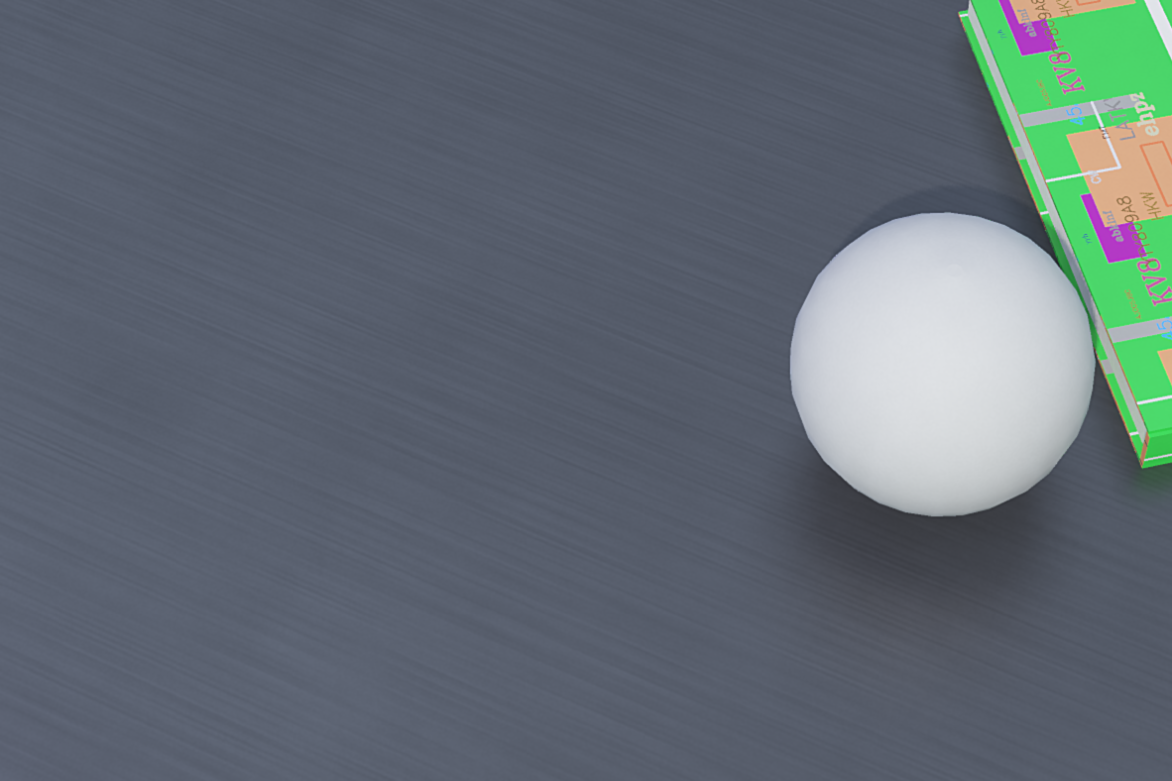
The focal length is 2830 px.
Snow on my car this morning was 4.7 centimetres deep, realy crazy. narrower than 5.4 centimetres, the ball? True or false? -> false
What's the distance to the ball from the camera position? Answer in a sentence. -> The distance between the lens and the ball is 58.8 centimetres.
